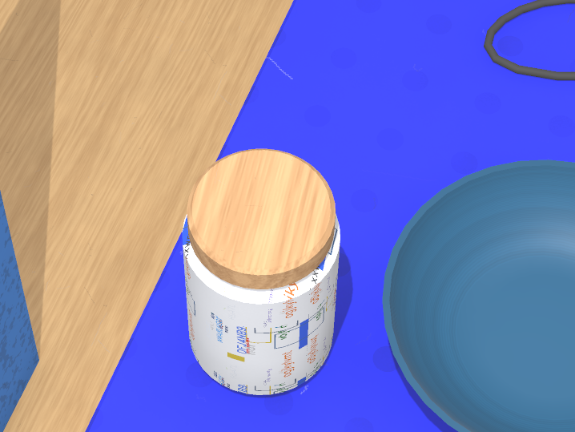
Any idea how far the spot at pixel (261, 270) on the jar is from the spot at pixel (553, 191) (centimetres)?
About 17.8 cm.
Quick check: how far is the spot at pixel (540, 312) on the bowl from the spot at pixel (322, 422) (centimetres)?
About 10.8 cm.
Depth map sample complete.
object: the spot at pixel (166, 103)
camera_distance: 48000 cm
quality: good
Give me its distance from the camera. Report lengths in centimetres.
It looks closer to 173.3 cm, so I'd double-check that 48000 cm.
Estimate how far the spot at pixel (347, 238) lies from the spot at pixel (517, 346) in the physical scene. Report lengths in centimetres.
About 9.1 cm.
